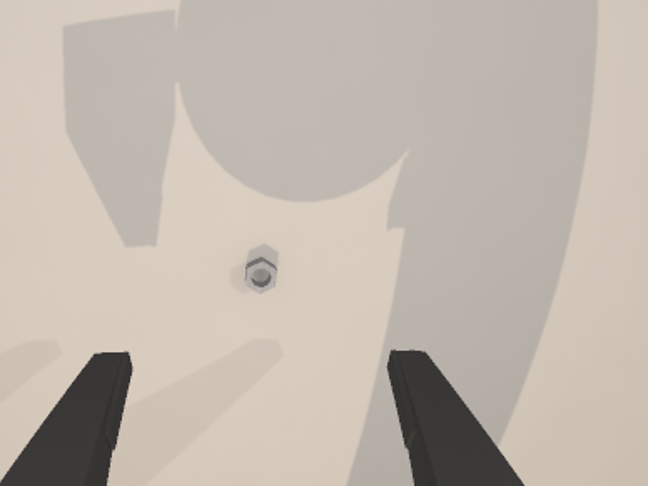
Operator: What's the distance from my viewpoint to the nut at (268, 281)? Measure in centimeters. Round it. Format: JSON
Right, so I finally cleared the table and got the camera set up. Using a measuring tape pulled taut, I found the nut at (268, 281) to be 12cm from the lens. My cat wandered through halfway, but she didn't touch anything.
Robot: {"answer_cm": 12}
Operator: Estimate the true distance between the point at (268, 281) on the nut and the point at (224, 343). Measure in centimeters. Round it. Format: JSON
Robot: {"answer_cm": 2}
